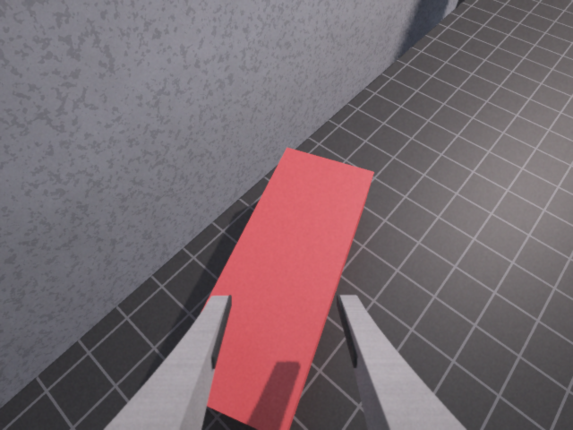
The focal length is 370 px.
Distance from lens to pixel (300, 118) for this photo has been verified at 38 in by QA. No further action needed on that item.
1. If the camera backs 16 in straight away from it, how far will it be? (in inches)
54
